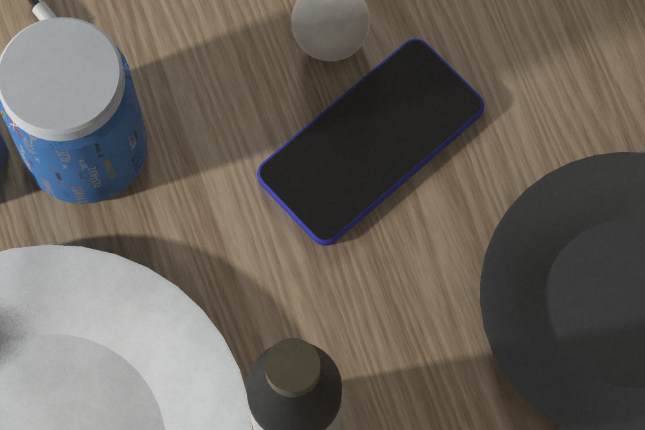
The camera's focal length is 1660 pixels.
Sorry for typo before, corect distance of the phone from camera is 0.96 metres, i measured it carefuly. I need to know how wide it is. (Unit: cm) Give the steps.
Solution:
Depth ≈ 96.0 cm (from the question)
Opposite edges: (336, 100), (405, 181)
Span in pixels = √((405 - 336)² + (181 - 100)²) = 106 px
True span = depth × span in pixels / focal length = 96.0 × 106 / 1660 = 6.1 cm
